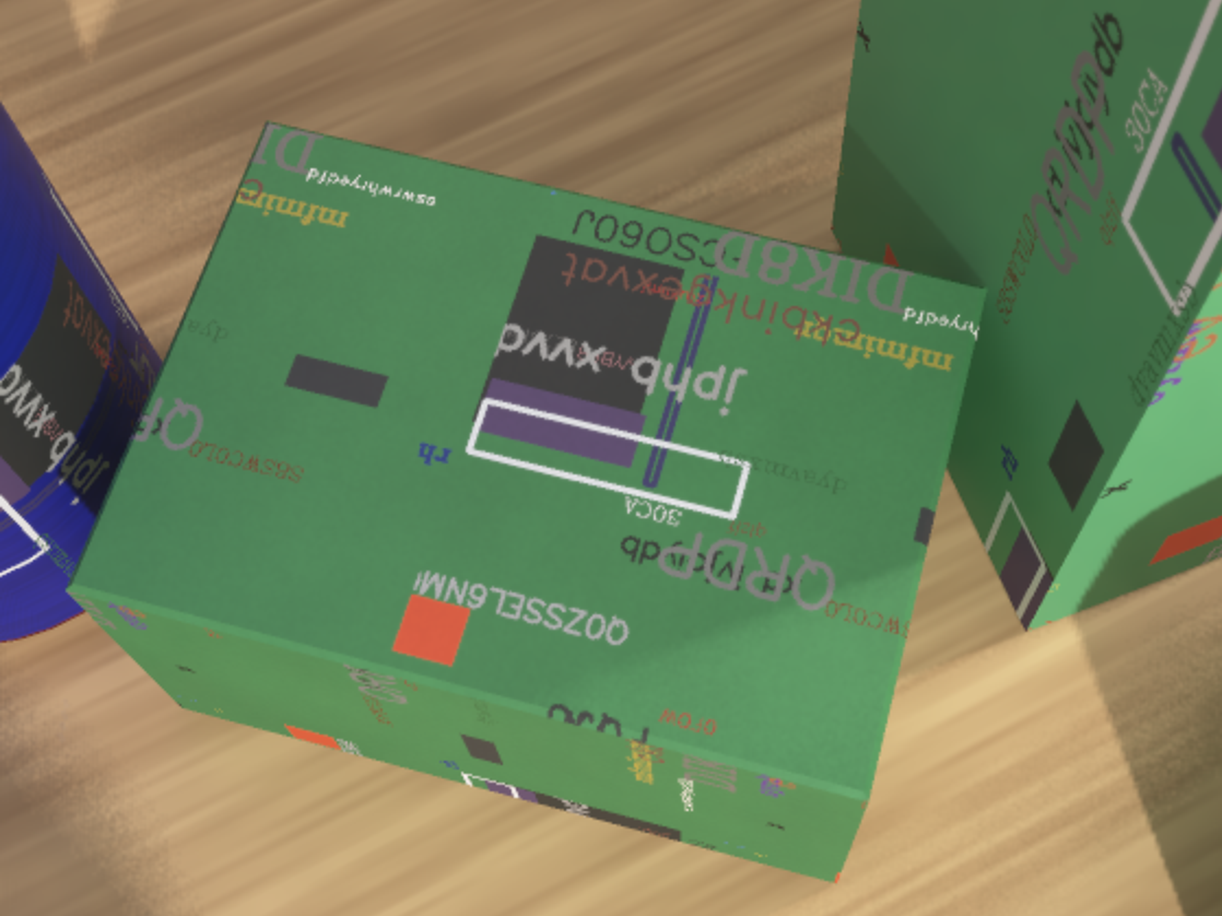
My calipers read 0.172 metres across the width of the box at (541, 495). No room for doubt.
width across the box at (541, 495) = 0.172 metres
